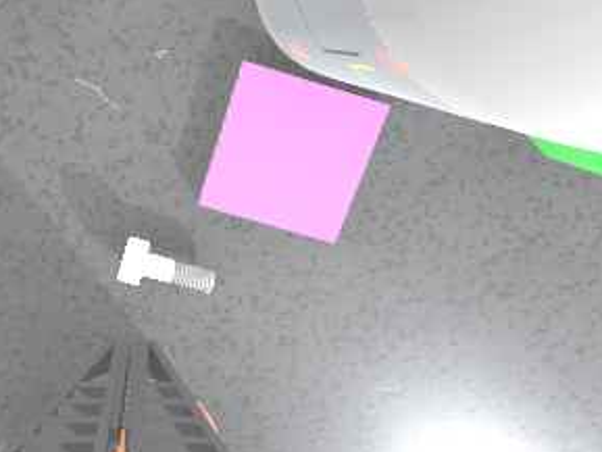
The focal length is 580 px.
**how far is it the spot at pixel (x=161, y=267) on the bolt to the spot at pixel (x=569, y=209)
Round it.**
Approximately 0.14 m

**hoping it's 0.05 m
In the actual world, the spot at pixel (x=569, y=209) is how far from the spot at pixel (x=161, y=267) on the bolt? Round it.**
Approximately 0.14 m

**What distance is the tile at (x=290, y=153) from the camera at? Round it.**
Approximately 0.19 m

